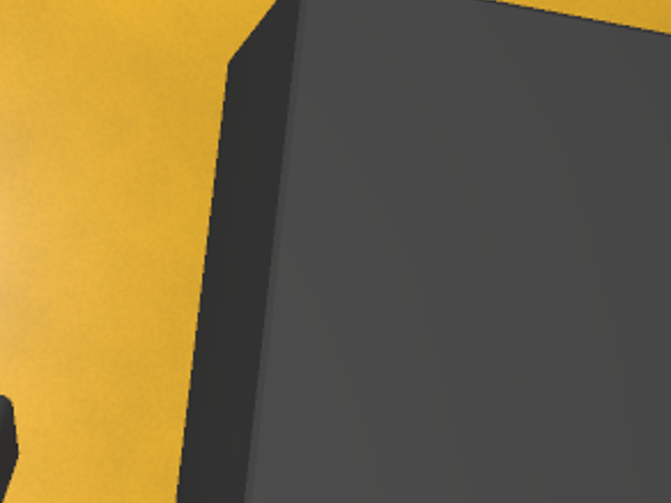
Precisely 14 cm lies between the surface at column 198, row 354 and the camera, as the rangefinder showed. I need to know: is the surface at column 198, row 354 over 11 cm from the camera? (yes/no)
Yes

